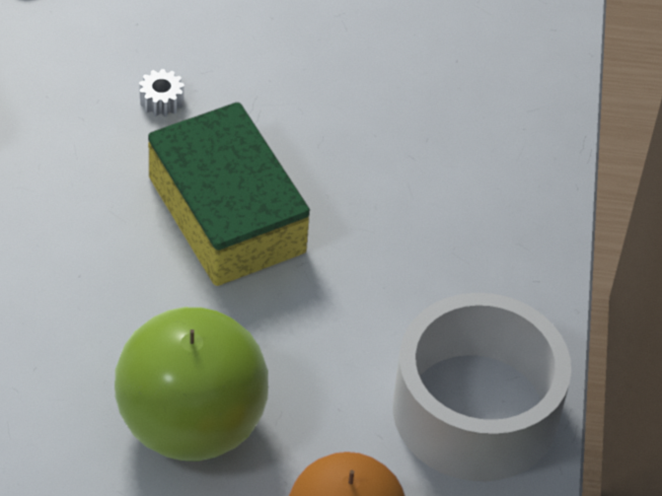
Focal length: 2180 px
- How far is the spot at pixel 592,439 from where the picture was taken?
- 205.6 centimetres
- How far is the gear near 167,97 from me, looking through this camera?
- 134 centimetres
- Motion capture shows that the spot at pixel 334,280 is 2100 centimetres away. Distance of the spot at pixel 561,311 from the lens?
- 127.3 centimetres
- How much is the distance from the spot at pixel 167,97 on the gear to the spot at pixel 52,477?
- 27.4 centimetres
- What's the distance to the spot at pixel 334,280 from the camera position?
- It looks closer to 127.7 centimetres, so I'd double-check that 2100 centimetres.
